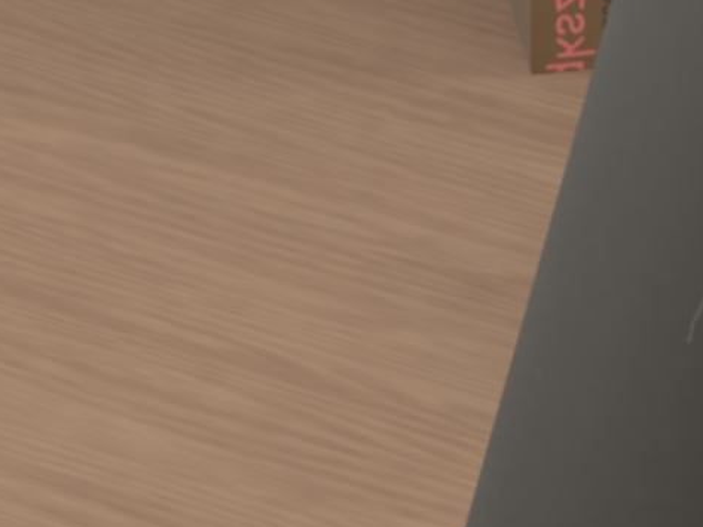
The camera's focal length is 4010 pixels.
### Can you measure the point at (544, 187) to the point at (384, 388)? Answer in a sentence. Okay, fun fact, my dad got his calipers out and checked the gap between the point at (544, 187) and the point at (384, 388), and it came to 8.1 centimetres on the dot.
It comes to 8.1 centimetres.

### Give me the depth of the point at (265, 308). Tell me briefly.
88.8 centimetres.

